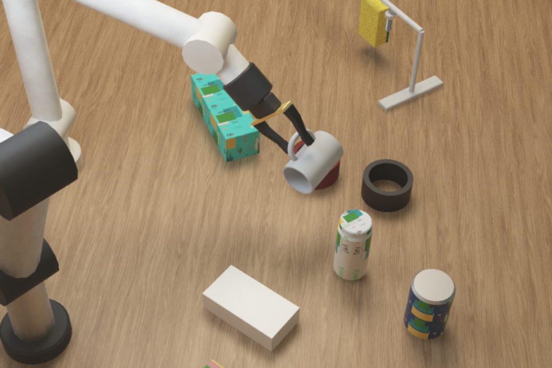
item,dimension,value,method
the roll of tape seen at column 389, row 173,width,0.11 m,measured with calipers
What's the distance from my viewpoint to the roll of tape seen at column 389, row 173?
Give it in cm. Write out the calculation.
True span ≈ 11.0 cm (from the question)
Opposite edges: (362, 182), (411, 188)
Apparent span = √((411 - 362)² + (188 - 182)²) = 49 px
Focal length ≈ 920 px
Depth = focal length × true span / apparent span = 920 × 11.0 / 49 = 206.5 cm
